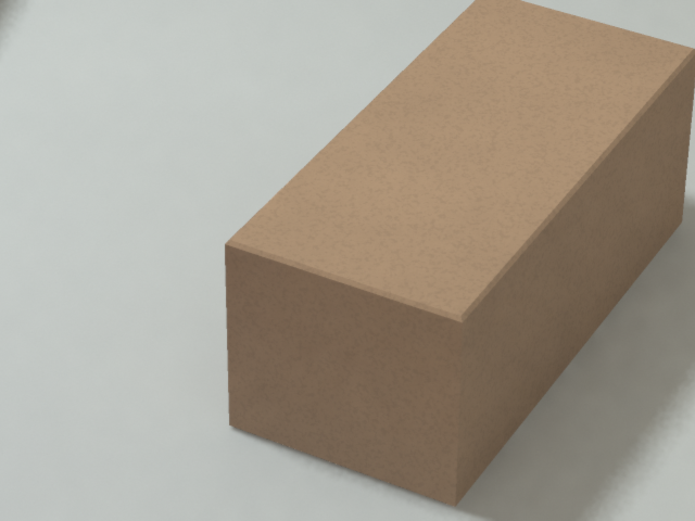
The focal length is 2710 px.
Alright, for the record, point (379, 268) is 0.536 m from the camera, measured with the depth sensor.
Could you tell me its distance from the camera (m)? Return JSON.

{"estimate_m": 0.536}

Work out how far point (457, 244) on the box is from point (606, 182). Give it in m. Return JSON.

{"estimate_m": 0.048}

